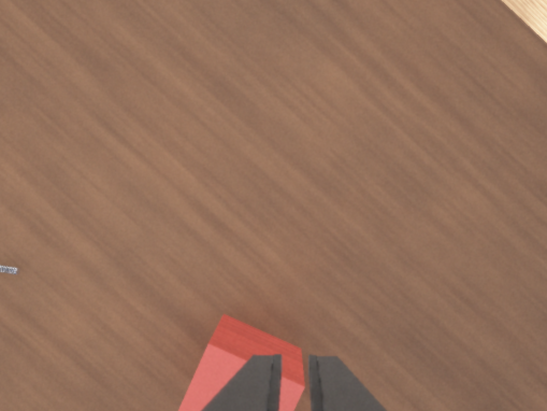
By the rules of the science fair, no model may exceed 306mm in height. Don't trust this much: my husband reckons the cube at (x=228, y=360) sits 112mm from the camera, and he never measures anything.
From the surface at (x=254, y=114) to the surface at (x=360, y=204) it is 59mm.
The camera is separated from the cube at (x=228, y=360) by 149mm.
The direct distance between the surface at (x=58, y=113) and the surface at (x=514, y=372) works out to 225mm.
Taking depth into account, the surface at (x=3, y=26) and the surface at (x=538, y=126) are 228mm apart.
